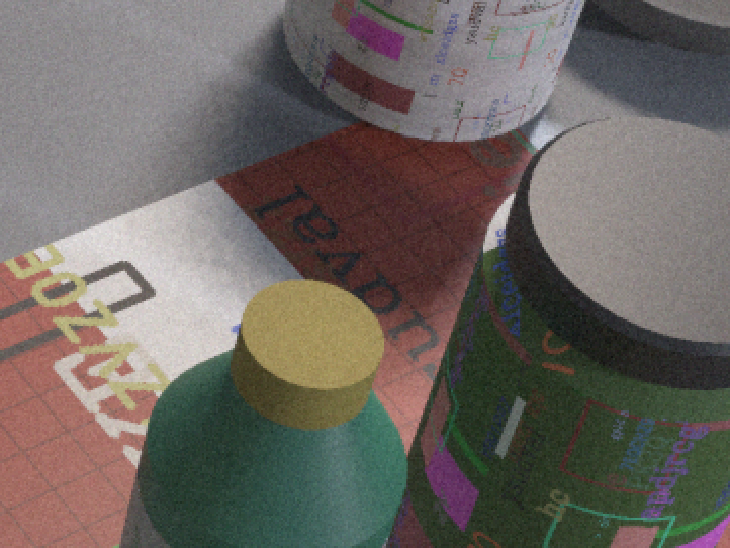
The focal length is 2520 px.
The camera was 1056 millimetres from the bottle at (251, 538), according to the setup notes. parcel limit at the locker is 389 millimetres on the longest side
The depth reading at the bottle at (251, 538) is 1056 millimetres.
